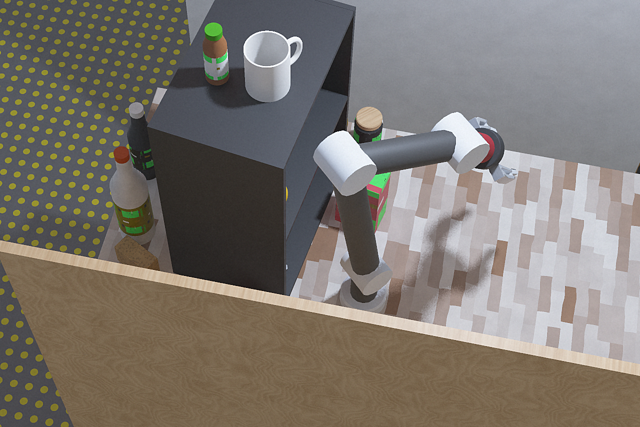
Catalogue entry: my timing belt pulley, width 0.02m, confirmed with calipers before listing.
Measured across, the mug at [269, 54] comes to 0.08m.
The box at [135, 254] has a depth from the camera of 2.43m.
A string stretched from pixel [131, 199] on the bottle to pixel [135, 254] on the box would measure 0.14m.
